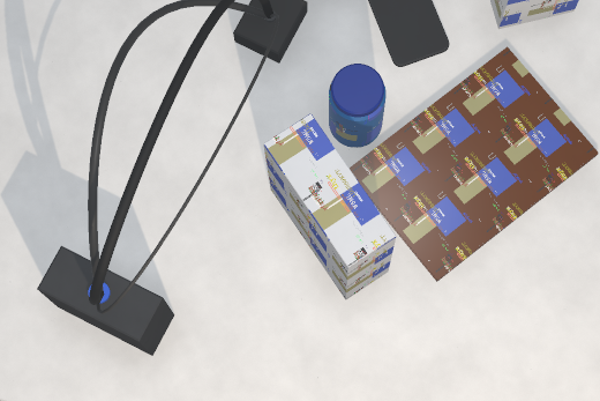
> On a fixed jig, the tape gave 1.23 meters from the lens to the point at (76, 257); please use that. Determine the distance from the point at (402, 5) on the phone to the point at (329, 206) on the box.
About 0.29 meters
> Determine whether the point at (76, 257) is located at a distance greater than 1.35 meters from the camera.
No
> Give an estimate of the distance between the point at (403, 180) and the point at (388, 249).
About 0.15 meters
